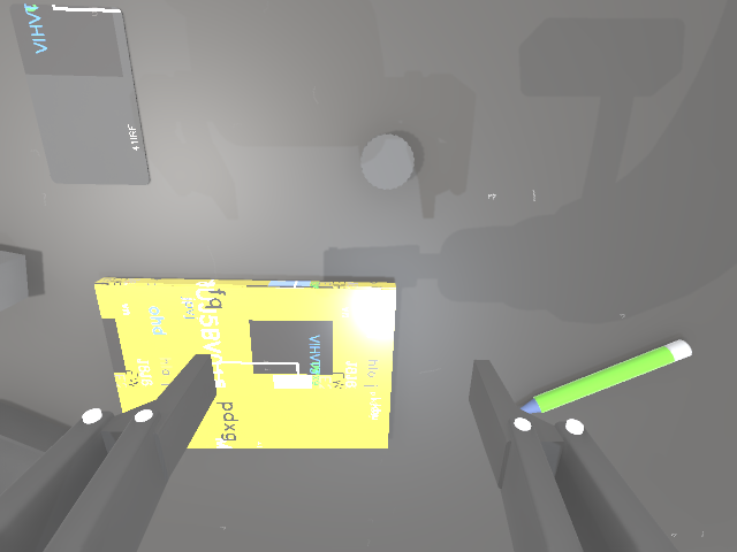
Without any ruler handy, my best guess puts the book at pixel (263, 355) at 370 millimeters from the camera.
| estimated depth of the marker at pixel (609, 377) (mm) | 266 |
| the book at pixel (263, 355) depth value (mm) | 254 |
